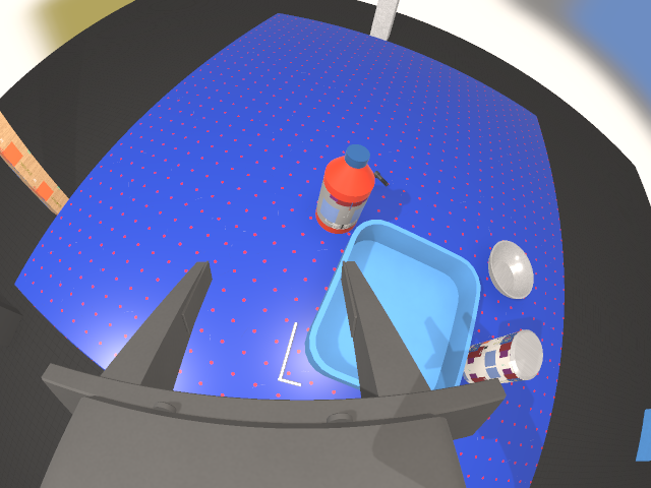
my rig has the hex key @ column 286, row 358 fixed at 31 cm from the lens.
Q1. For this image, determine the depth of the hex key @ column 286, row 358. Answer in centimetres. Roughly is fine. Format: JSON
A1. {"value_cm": 31}

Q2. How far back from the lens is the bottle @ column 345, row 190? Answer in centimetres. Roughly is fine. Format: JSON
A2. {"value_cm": 31}

